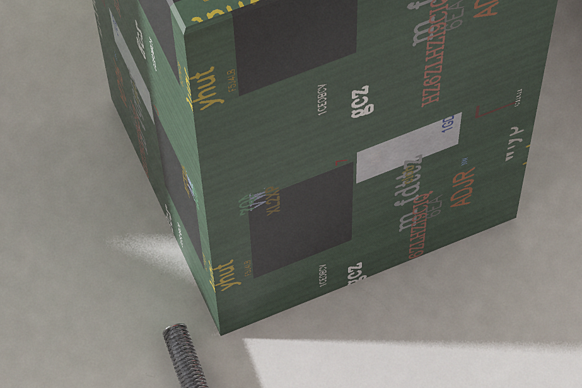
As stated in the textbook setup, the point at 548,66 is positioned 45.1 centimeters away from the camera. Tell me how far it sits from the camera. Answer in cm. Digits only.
45.1
